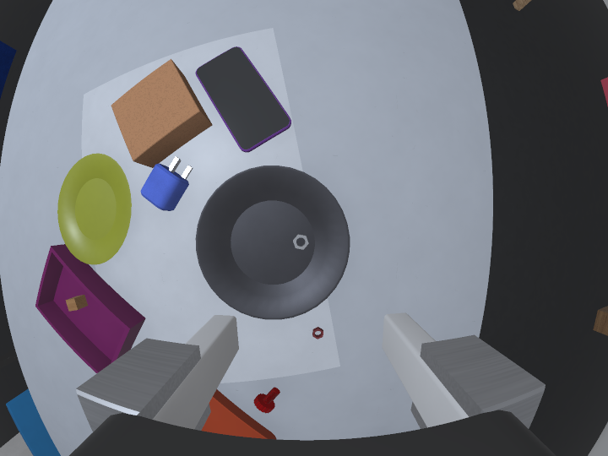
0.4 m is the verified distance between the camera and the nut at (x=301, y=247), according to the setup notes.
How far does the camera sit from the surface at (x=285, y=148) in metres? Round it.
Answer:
About 0.41 m
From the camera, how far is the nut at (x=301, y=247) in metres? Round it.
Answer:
0.4 m
